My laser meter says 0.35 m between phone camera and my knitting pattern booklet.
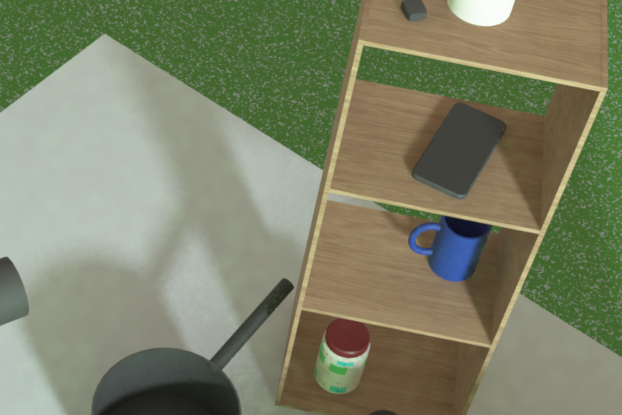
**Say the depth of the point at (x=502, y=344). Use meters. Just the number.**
2.11

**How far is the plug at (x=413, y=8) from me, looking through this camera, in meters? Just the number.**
1.46

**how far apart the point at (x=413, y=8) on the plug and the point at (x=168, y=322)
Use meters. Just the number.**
0.77

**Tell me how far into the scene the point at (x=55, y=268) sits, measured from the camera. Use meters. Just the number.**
2.08

